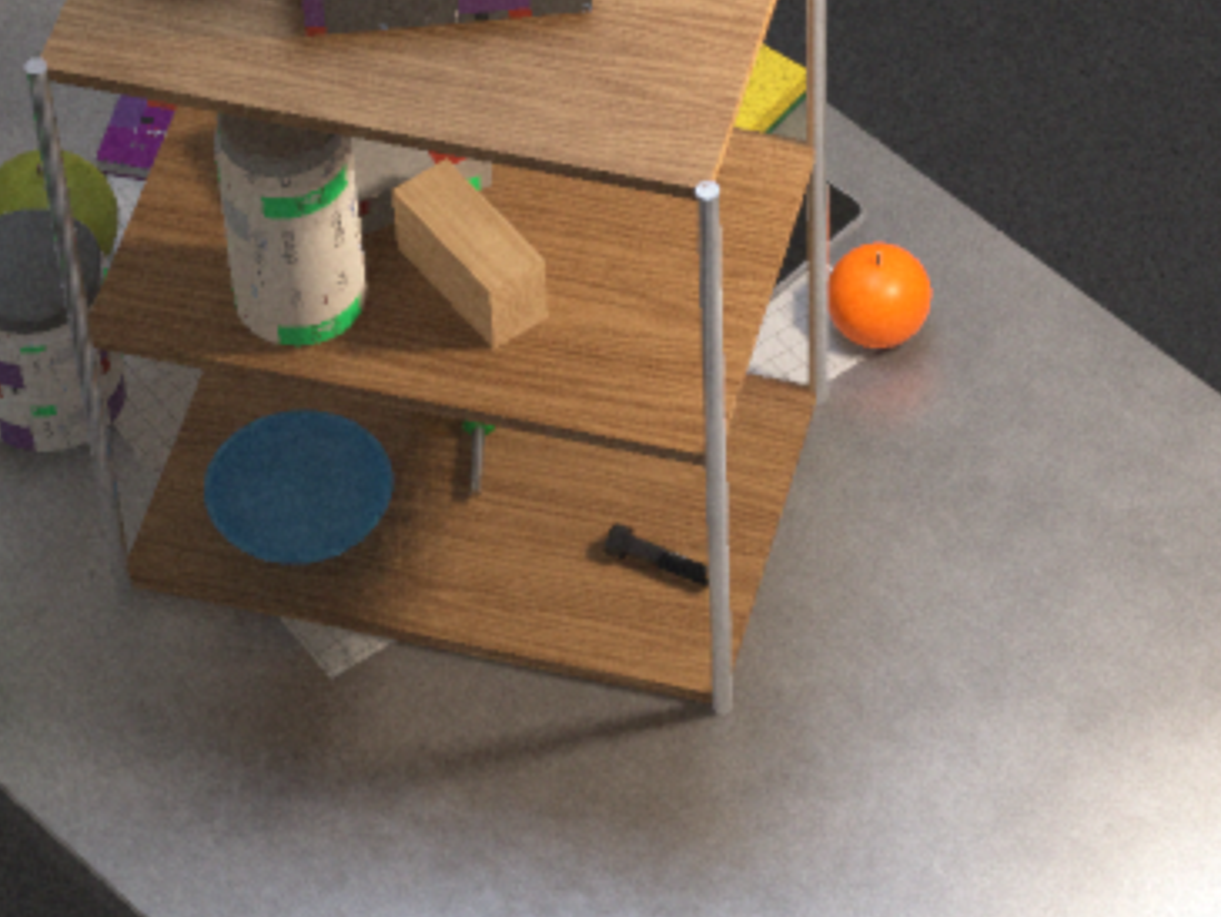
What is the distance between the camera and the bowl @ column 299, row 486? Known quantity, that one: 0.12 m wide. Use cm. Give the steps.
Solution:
Real size = 12.0 cm (your figure)
Edge pixels: (239, 545), (357, 427)
Apparent size = √((357 - 239)² + (545 - 427)²) = 167 px
Focal length ≈ 5520 px
Distance = focal length · real size / apparent size = 5520 · 12.0 / 167 = 396.6 cm
